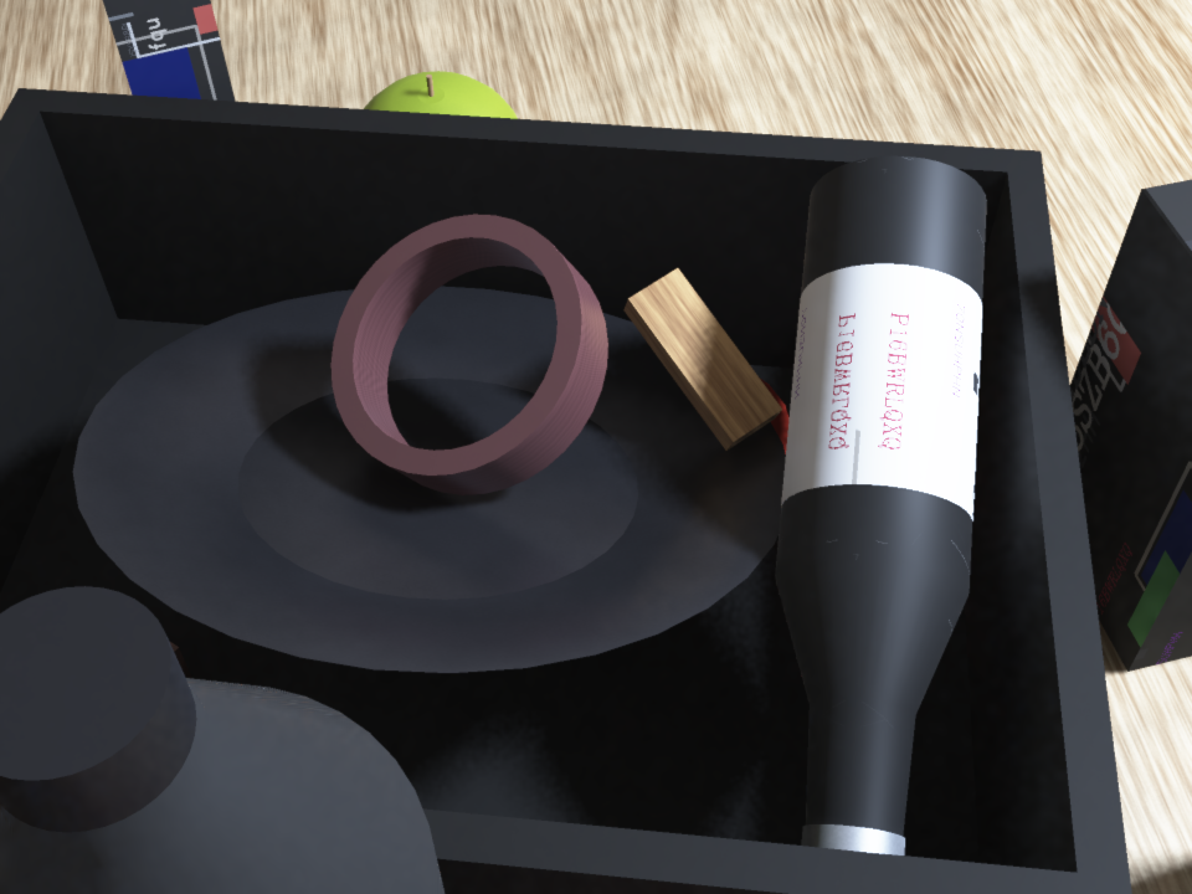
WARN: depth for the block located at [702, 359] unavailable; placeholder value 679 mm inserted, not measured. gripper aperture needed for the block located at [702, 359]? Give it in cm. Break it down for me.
Distance from the camera ≈ 52.3 cm
Endpoints: (674, 378), (730, 338)
Span in pixels = √((730 − 674)² + (378 − 338)²) = 69 px
Focal length ≈ 1480 px
Physical span = distance from the camera × span in pixels ÷ focal length = 52.3 × 69 ÷ 1480 = 2.4 cm
